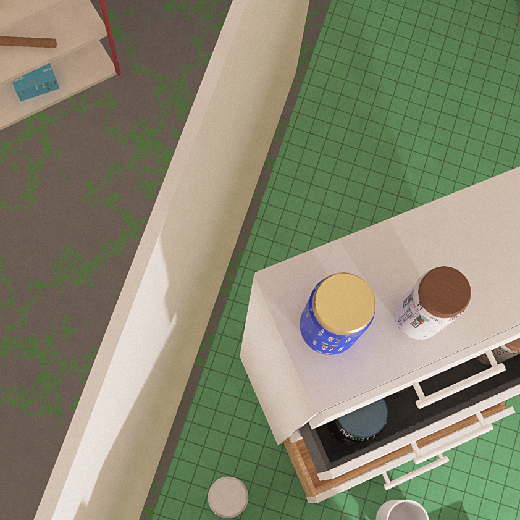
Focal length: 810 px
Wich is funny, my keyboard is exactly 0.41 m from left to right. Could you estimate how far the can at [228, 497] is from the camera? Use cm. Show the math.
Physical span ≈ 7.2 cm
Edges: (208, 497), (247, 497)
Span in pixels = 247 − 208 = 39 px
Depth = focal length × physical span ÷ span in pixels = 810 × 7.2 ÷ 39 = 149.5 cm
